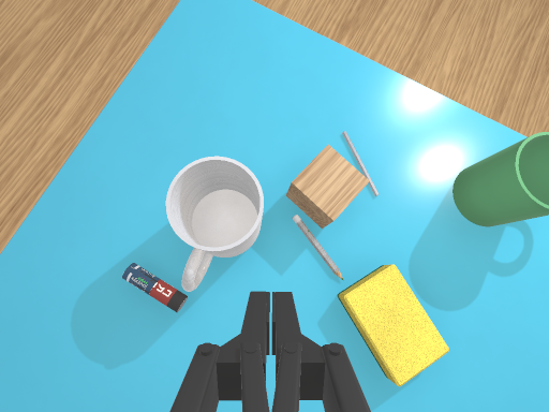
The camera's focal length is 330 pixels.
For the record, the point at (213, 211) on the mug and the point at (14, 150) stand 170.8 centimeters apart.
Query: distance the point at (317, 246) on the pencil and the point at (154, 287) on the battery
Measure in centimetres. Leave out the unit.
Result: 22.5
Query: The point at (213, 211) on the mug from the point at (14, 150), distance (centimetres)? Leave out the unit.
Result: 170.8
